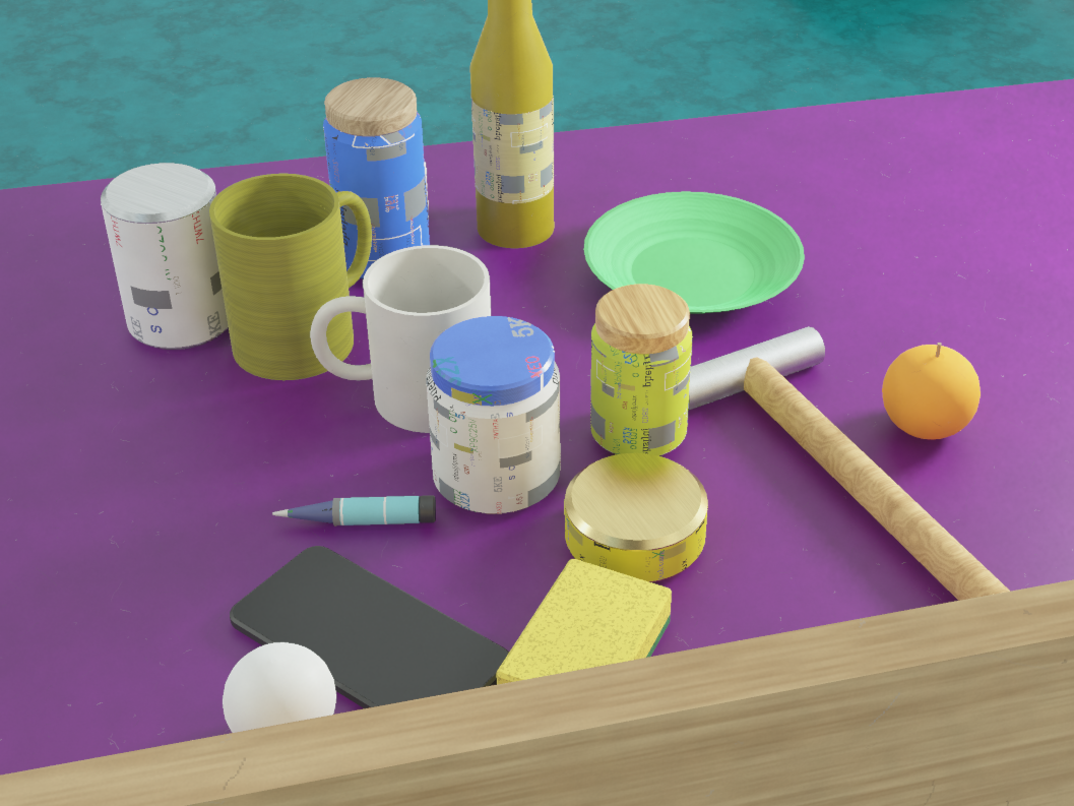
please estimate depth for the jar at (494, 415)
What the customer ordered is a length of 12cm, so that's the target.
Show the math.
Actual size ≈ 12.0 cm
Endpoints: (492, 316), (492, 513)
Size in the image = 513 − 316 = 197 px
Focal length ≈ 1560 px
Depth = focal length × actual size ÷ size in the image = 1560 × 12.0 ÷ 197 = 95.0 cm
